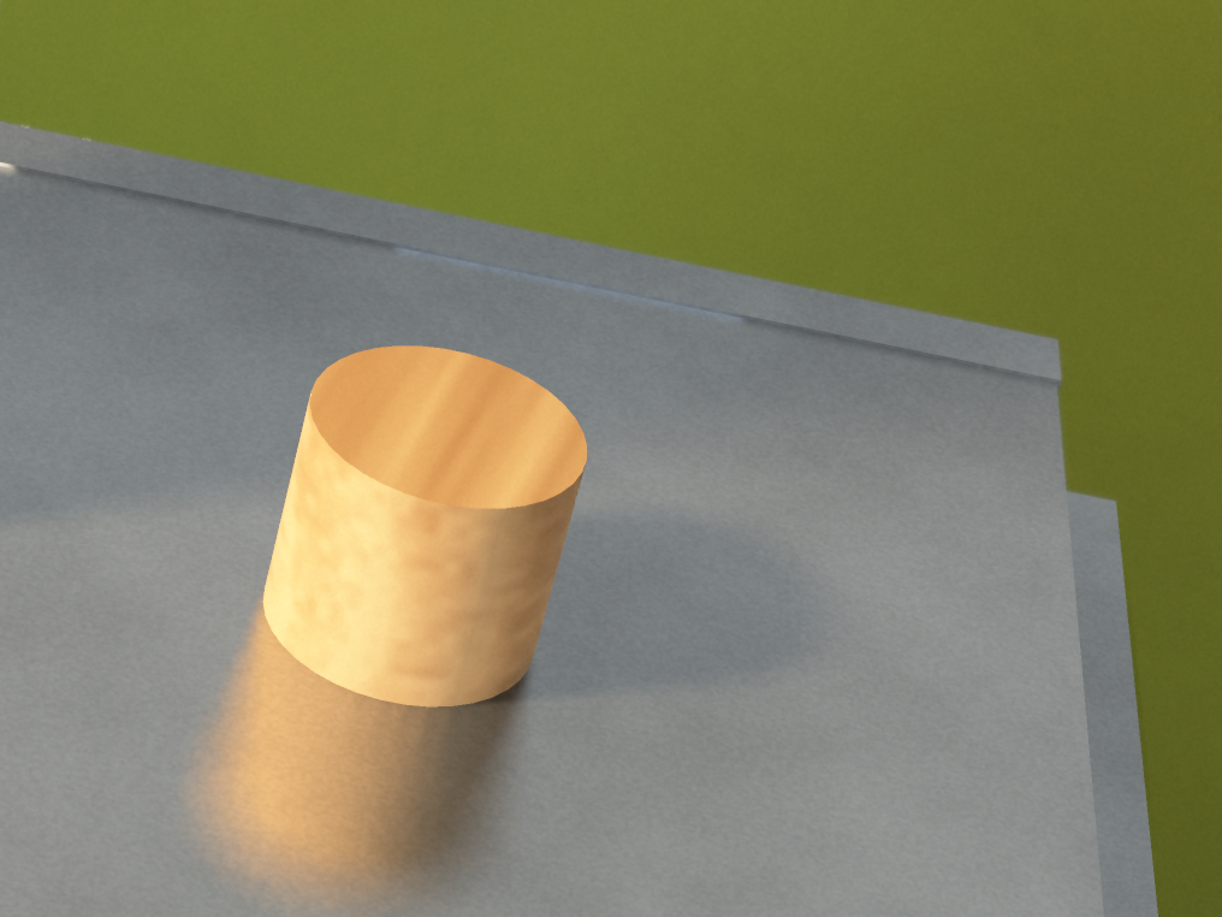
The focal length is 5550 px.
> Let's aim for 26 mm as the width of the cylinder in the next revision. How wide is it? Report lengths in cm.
3.2 cm
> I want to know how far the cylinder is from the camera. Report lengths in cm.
61.8 cm
